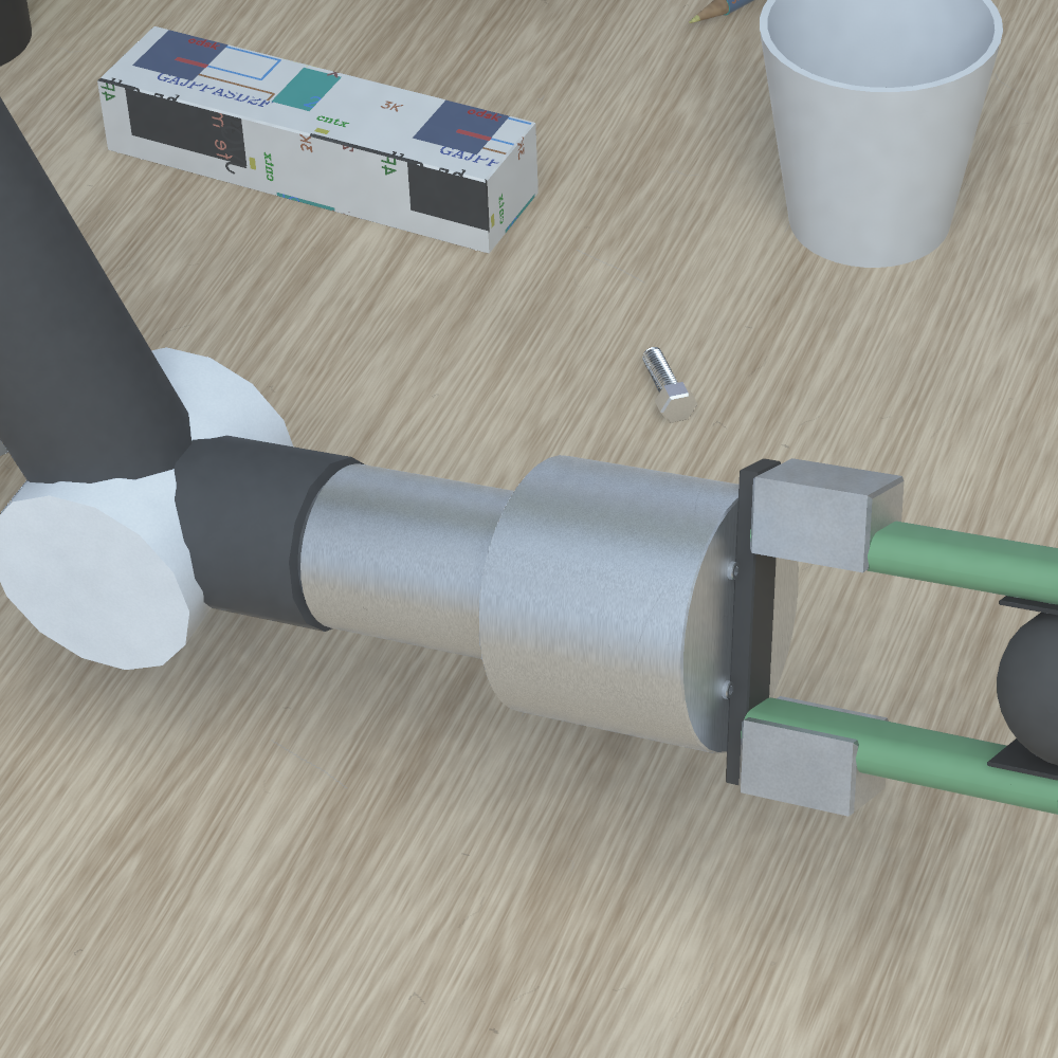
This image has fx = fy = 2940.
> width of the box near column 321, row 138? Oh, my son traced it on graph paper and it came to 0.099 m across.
0.099 m
